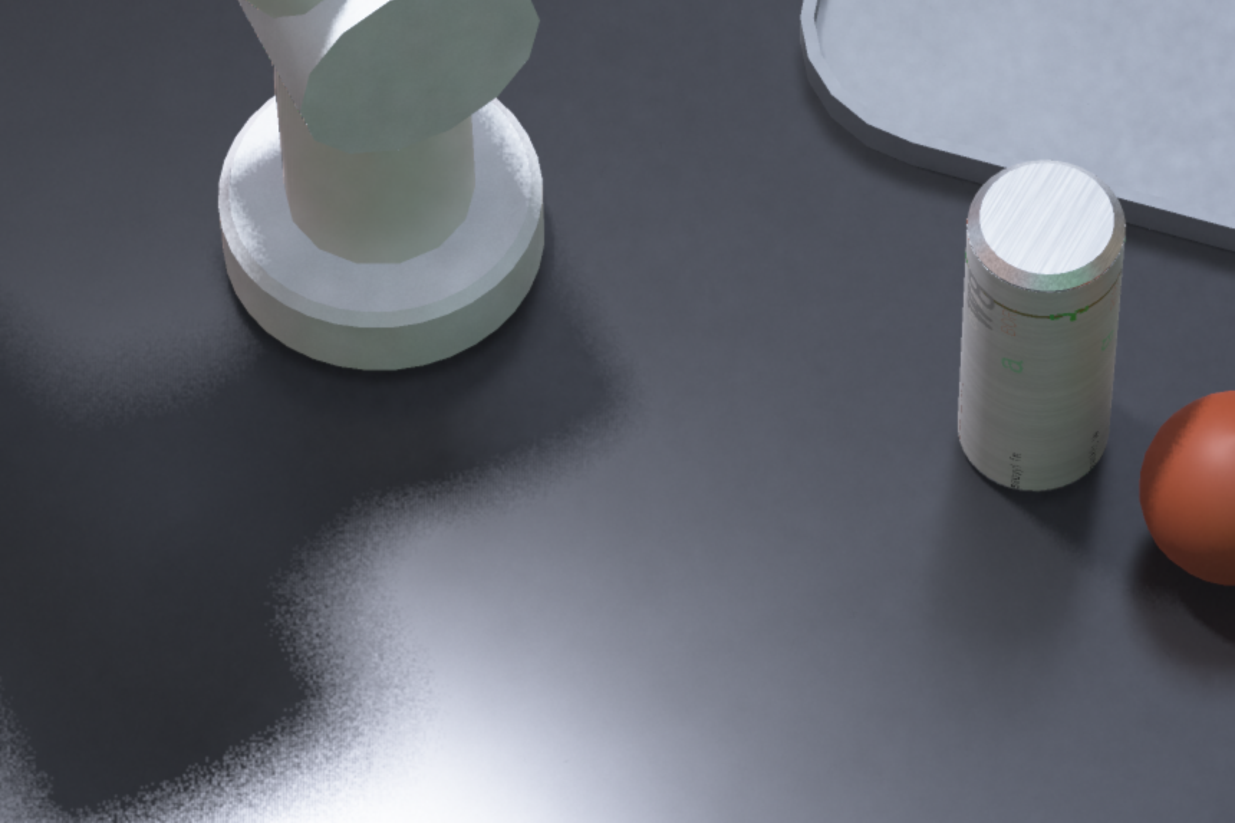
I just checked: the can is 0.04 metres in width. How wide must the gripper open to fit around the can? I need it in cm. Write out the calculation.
Physical size = 4.0 cm (from the question)
There's nothing to calculate: the width is 4.0 cm.
